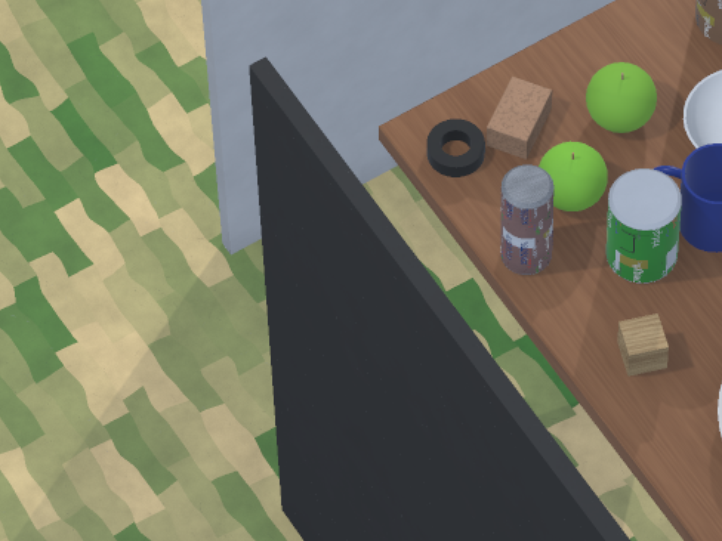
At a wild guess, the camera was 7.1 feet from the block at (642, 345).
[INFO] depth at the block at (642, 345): 14.9 feet.
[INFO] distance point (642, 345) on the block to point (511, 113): 1 foot.
